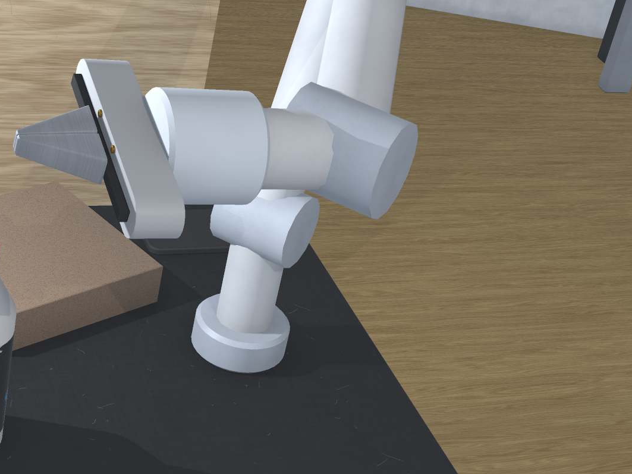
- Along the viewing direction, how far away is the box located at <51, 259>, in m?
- 1.34 meters
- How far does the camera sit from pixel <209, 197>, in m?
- 0.89 meters
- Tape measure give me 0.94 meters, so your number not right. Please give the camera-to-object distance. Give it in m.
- 0.94 meters
